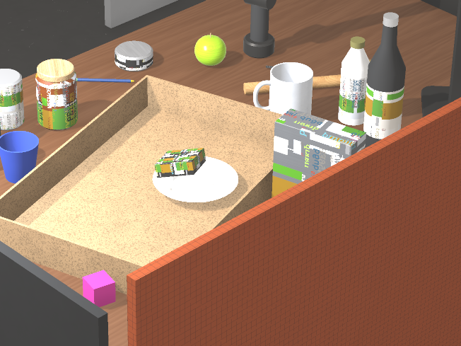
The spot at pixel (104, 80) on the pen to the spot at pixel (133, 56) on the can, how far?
0.09 m

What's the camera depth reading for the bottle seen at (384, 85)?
Roughly 3.52 m.

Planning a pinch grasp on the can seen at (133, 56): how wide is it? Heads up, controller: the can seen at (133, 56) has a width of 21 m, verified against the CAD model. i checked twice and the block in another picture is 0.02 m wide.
It looks closer to 0.08 m, so I'd double-check that 21 m.

